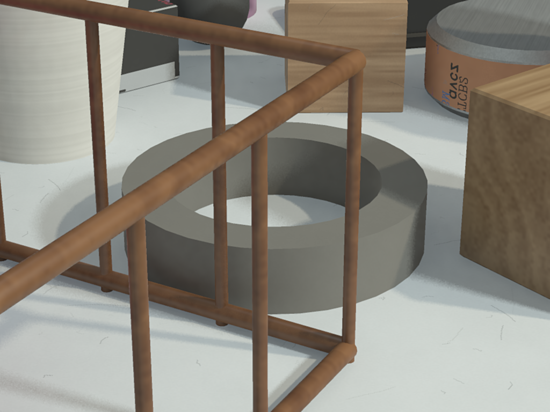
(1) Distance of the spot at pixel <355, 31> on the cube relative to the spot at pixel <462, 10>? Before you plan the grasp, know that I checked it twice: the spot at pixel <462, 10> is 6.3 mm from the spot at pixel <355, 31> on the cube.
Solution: It looks closer to 6.3 cm, so I'd double-check that 6.3 mm.
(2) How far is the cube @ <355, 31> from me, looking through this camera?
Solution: 59.5 cm.
